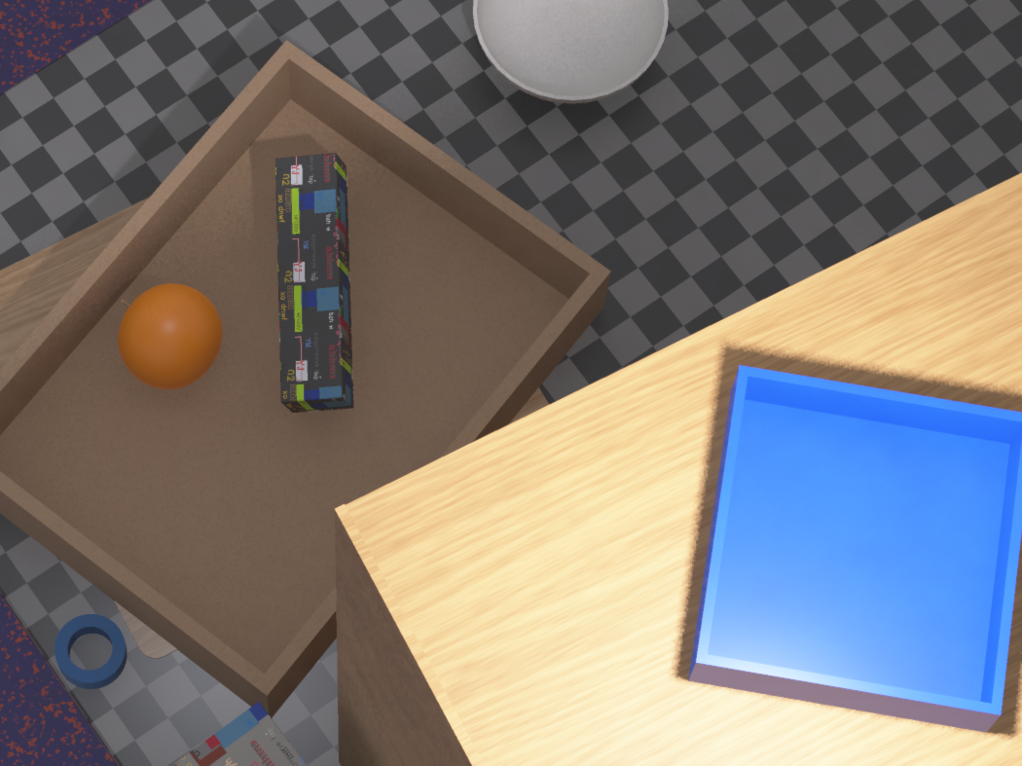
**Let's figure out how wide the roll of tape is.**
5 cm.

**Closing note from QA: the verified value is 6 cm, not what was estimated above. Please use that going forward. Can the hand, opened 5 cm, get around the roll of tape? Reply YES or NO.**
NO.

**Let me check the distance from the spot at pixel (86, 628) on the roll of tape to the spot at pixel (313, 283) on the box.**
35 cm.

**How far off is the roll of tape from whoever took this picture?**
264 cm.

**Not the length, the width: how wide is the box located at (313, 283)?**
6 cm.

